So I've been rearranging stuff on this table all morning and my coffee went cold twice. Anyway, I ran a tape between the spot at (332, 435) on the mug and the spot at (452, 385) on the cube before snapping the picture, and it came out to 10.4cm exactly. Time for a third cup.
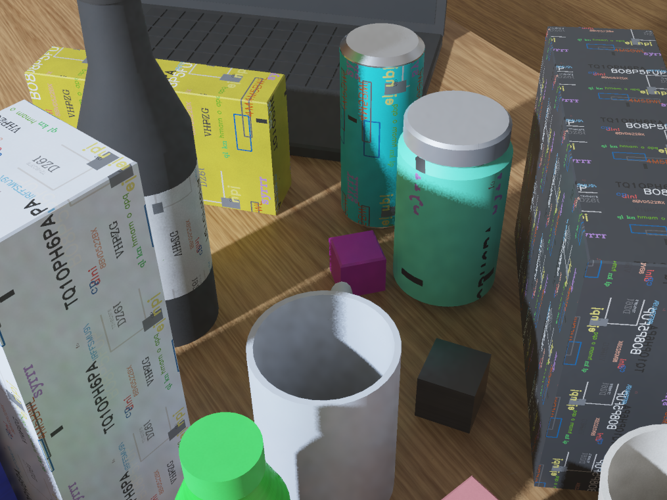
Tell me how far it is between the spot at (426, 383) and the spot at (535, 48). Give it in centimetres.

180cm

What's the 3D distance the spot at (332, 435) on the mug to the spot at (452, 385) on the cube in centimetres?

10.4cm

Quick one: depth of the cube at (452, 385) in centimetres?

45cm

